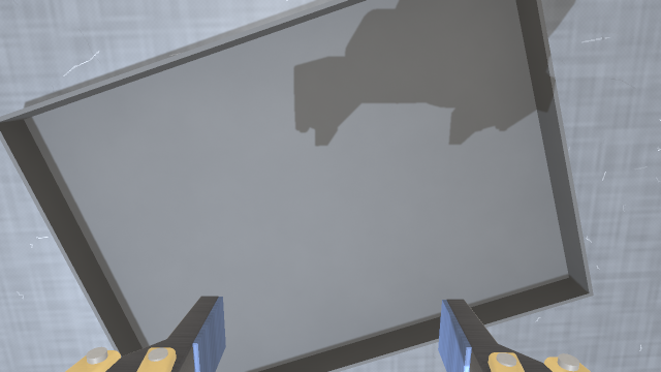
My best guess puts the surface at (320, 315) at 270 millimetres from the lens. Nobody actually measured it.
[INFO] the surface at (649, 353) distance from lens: 313 millimetres
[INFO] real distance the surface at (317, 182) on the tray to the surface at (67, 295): 196 millimetres
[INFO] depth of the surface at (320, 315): 293 millimetres
